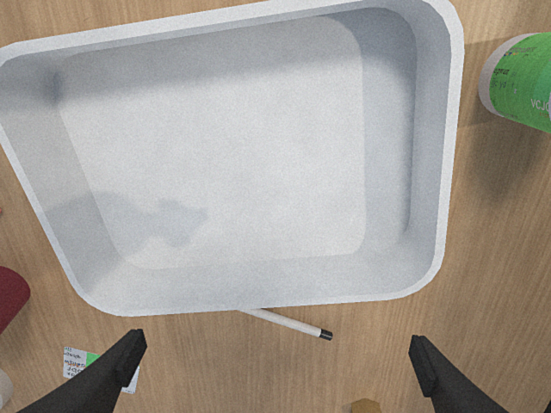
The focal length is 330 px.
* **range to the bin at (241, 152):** 10.2 inches
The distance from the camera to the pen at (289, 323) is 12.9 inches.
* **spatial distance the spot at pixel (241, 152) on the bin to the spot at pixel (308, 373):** 10.3 inches
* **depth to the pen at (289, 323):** 12.9 inches
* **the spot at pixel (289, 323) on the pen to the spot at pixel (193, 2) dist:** 11.1 inches
